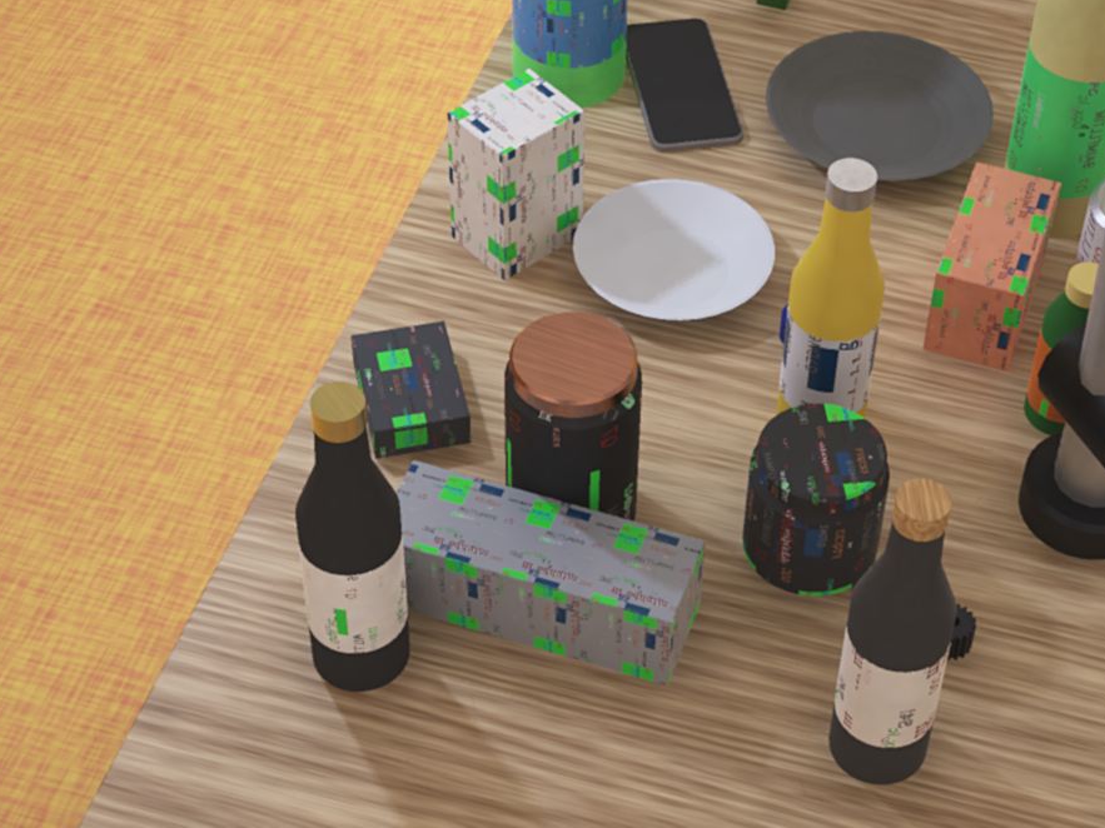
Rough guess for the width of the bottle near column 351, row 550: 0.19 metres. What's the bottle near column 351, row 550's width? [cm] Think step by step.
Depth ~ 133.4 cm
Edge pixels: (298, 540), (401, 532)
Apparent size = sqrt((401 - 298)**2 + (540 - 532)**2) = 103 px
Focal length ~ 2330 px
Physical size = depth * apparent size / focal length = 133.4 * 103 / 2330 = 5.9 cm
